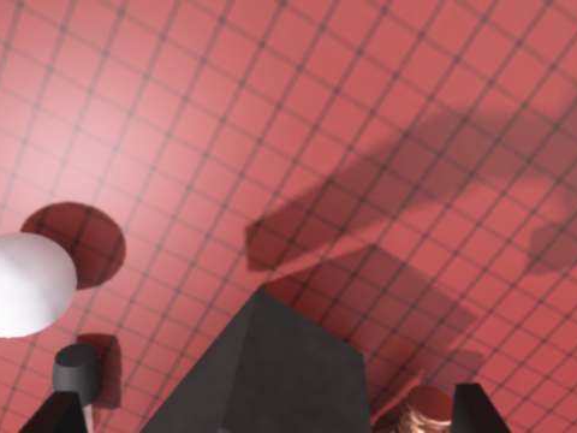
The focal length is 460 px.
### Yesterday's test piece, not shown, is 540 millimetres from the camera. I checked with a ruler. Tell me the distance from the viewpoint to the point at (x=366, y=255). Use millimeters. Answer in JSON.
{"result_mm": 146}

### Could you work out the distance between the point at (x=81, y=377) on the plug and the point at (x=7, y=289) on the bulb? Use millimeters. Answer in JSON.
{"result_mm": 46}

